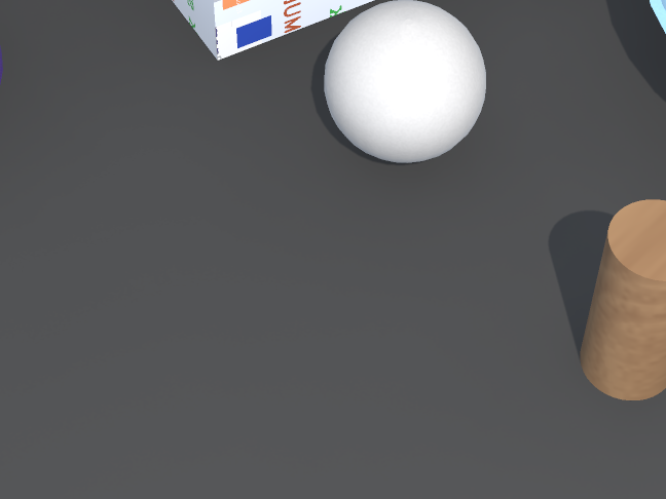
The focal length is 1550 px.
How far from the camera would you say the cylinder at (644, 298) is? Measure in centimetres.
31.7
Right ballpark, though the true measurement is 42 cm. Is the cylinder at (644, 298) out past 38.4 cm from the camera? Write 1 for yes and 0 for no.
1
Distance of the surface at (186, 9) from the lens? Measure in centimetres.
55.3
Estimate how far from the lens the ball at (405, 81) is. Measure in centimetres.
47.8
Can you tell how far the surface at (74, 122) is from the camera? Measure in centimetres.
52.7
